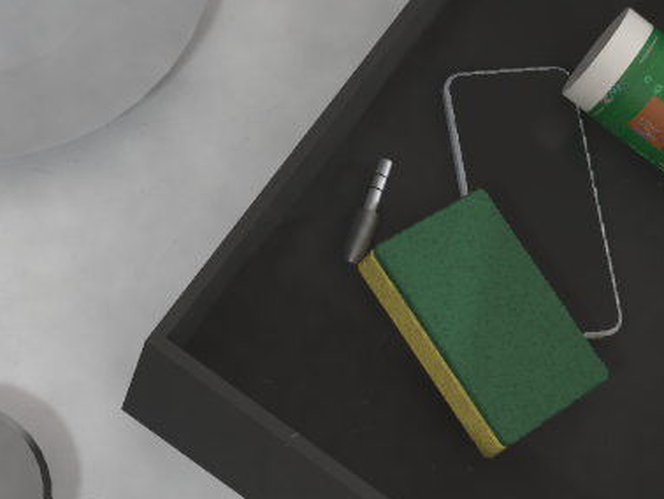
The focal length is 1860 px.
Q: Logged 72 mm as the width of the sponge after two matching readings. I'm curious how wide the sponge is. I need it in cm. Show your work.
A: Physical span = 7.2 cm (as stated)
Answer: 7.2 cm
